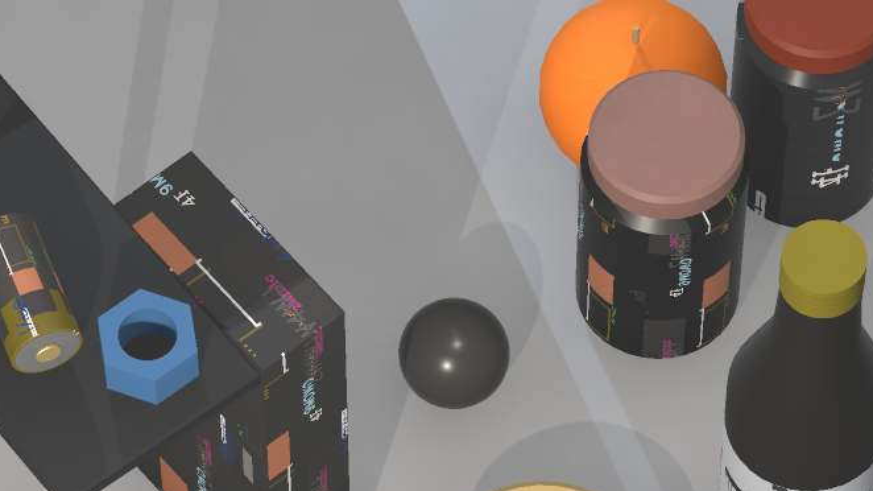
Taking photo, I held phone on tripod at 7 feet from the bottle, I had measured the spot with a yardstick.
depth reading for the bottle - 7 feet
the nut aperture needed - 0.1 feet
